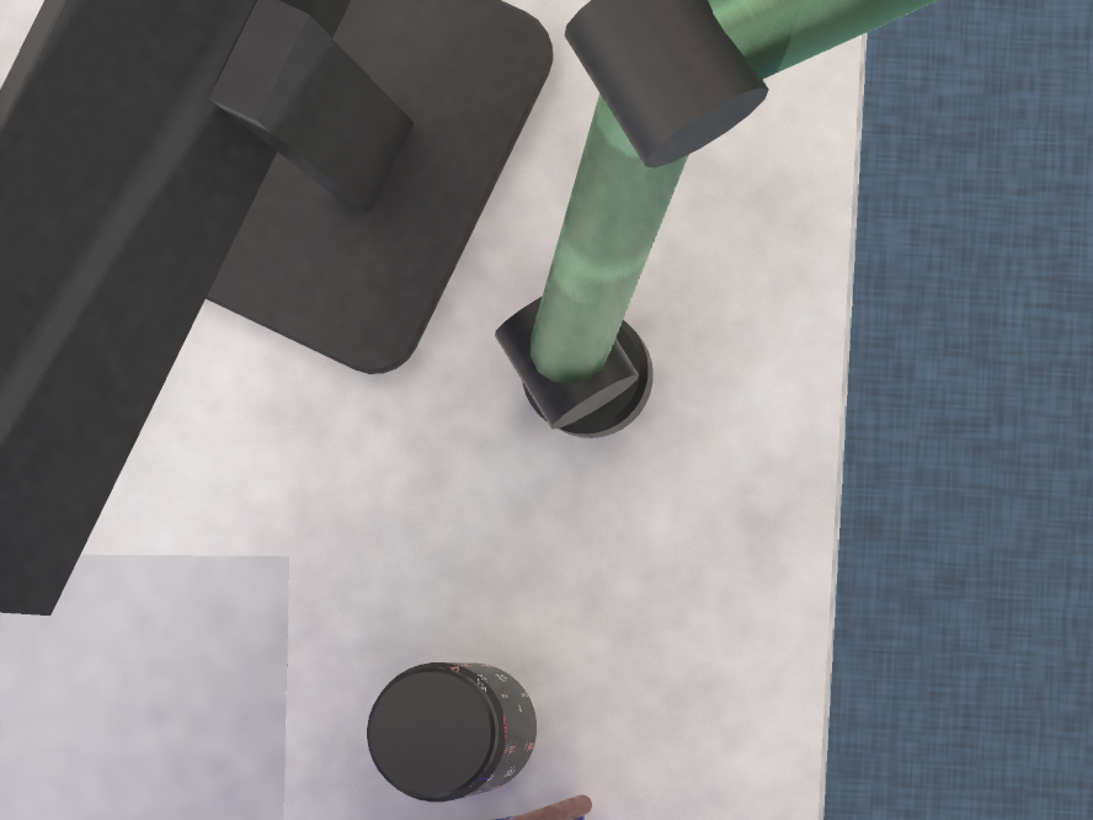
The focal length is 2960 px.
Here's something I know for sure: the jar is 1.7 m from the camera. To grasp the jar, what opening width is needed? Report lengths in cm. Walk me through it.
Depth = 170.0 cm (as stated)
Edge pixels: (451, 663), (451, 799)
Size in pixels = 799 - 663 = 136 px
Physical size = depth × size in pixels / focal length = 170.0 × 136 / 2960 = 7.8 cm
